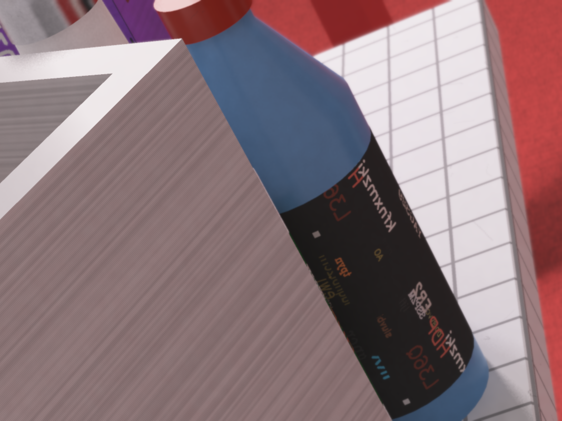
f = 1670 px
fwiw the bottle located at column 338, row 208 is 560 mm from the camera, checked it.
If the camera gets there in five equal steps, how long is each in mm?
112 mm
